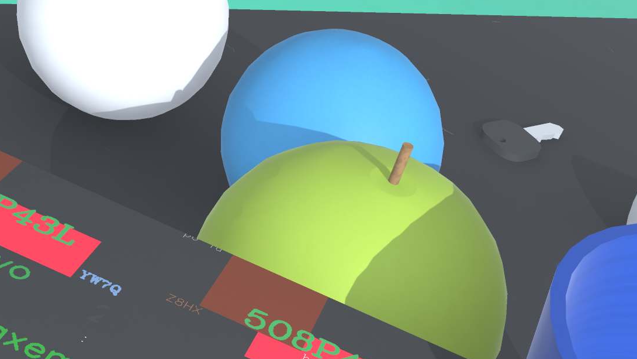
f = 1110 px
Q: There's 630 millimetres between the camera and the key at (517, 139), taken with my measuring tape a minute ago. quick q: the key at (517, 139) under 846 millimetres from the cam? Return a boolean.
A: true
